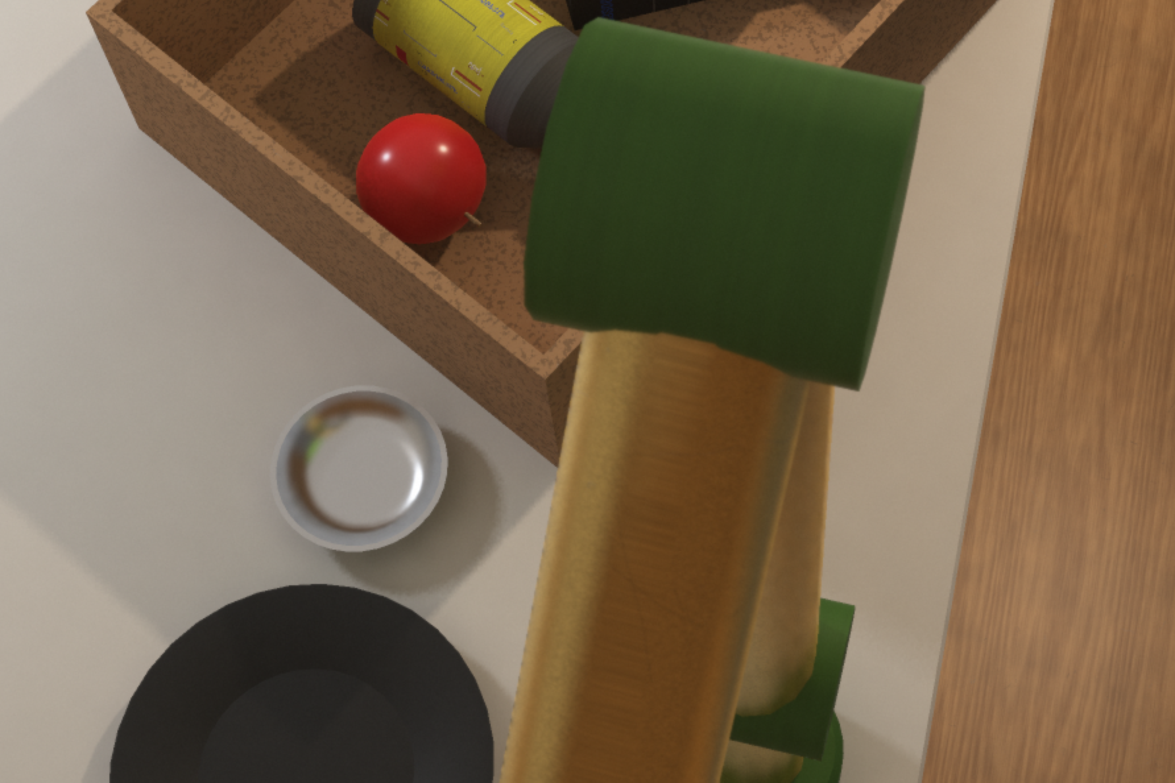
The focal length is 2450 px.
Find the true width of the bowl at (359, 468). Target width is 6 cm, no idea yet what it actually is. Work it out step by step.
Depth ≈ 120.8 cm
Opposite edges: (271, 467), (446, 467)
Size in pixels = 446 - 271 = 175 px
True size = depth × size in pixels / focal length = 120.8 × 175 / 2450 = 8.6 cm
